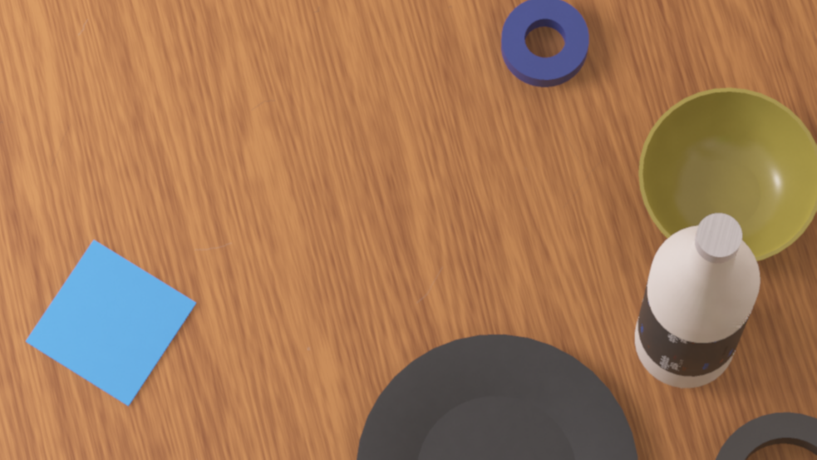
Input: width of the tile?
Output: 9 cm
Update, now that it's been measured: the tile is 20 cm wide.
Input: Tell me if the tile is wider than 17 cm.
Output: Yes
